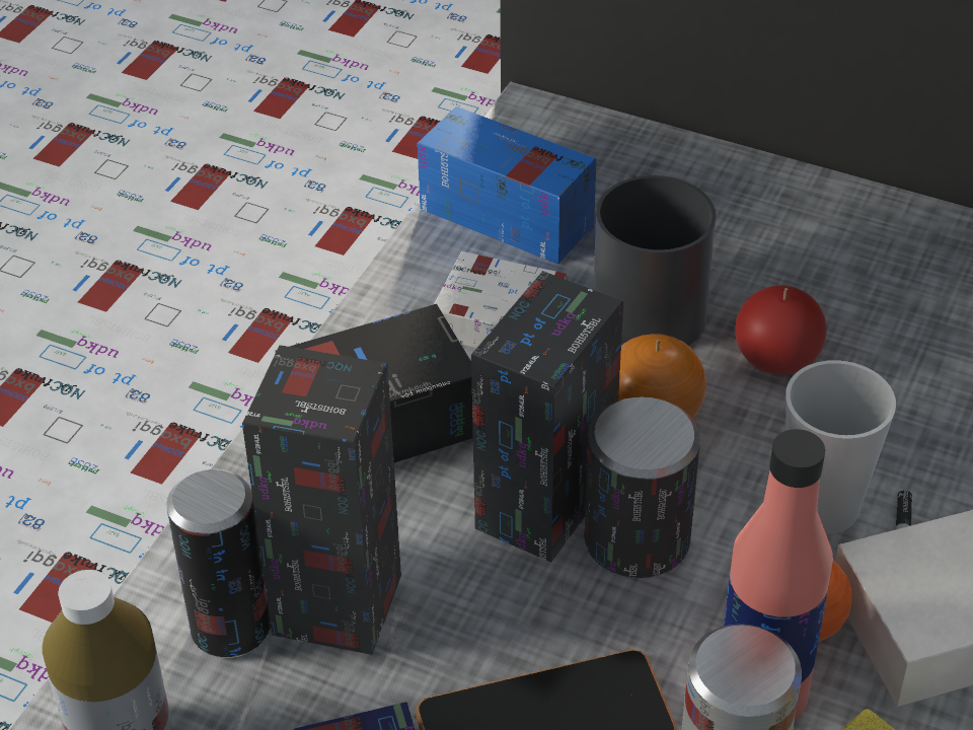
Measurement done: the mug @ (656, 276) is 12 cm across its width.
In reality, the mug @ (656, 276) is 12 cm wide.
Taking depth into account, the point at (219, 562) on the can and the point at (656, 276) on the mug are 56 cm apart.
